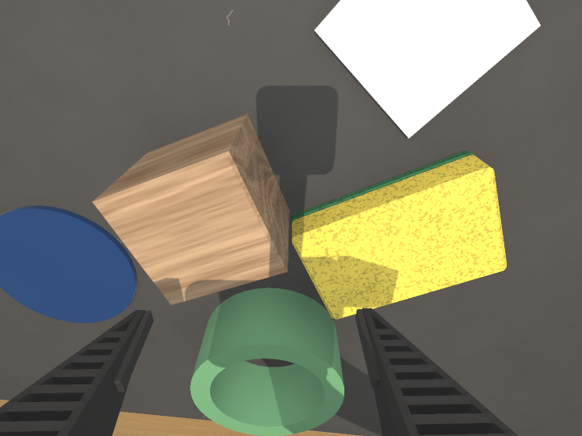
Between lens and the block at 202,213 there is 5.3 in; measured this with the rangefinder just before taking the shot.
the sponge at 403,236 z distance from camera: 7.1 in
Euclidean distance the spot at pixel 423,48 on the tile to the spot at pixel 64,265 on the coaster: 9.8 in
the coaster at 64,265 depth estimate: 8.7 in
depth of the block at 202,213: 5.3 in
